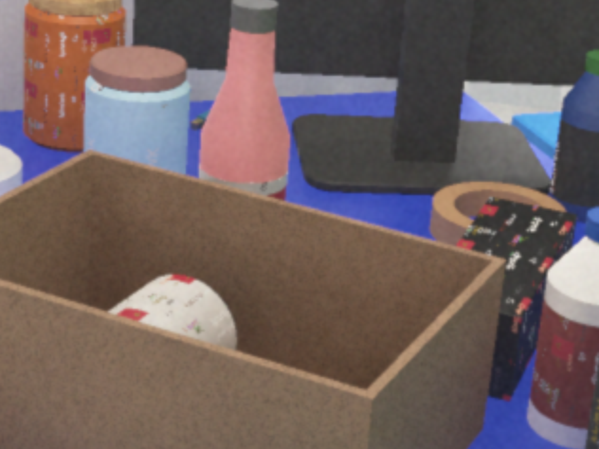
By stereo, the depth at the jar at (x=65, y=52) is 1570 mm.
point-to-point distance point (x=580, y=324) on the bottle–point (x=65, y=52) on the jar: 656 mm
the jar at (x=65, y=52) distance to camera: 1570 mm
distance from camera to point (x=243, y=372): 973 mm
